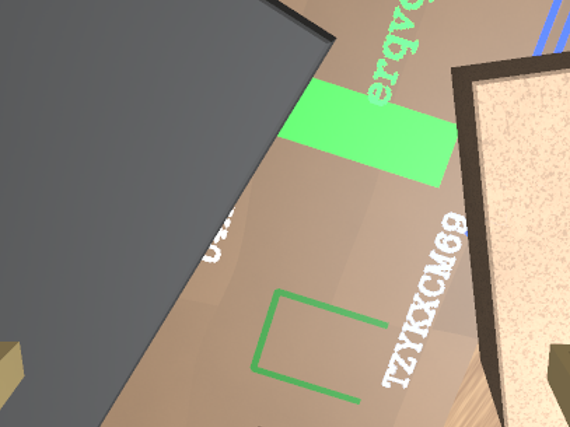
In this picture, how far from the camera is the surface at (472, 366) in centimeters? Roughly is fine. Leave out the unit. 22
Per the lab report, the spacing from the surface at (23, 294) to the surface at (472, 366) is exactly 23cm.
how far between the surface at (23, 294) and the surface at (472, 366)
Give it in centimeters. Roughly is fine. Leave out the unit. 23
